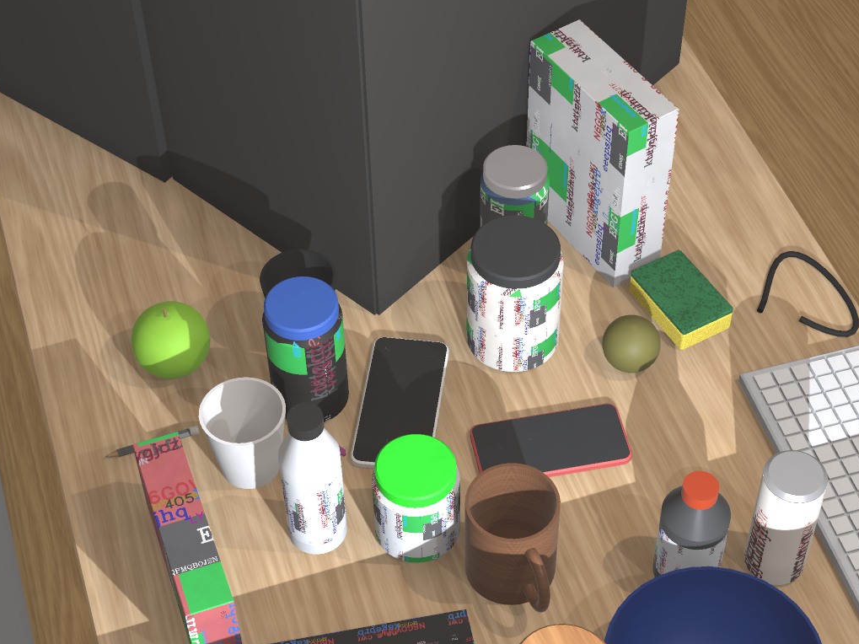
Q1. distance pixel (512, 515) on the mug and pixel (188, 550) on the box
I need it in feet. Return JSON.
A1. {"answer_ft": 0.9}

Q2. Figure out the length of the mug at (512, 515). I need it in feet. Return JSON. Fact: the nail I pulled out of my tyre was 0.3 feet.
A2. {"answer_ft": 0.4}

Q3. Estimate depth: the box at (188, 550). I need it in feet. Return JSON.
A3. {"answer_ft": 4.6}

